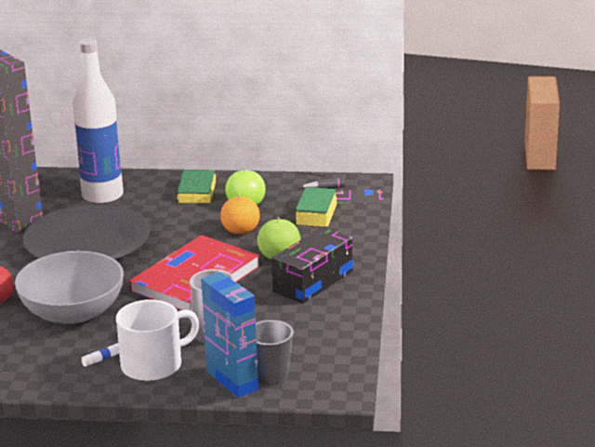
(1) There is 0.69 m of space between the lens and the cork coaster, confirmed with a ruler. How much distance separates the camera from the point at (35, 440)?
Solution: The distance from the camera to the point at (35, 440) is 3.44 m.
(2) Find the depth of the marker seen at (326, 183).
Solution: The z-distance from the camera to the marker seen at (326, 183) is 2.83 m.
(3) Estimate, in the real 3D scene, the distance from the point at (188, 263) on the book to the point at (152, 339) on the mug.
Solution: The segment joining the point at (188, 263) on the book and the point at (152, 339) on the mug has a length of 0.32 m.
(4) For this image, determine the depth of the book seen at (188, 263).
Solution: Along the camera's viewing axis, the book seen at (188, 263) is 2.57 m out.
